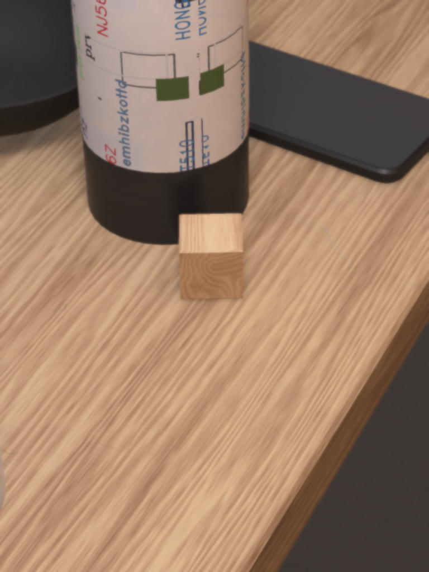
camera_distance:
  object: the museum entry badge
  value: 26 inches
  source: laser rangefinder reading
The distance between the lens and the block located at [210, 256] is 28 inches.
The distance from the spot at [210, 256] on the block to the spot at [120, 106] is 3 inches.
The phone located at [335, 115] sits 32 inches from the camera.
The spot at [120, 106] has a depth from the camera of 28 inches.
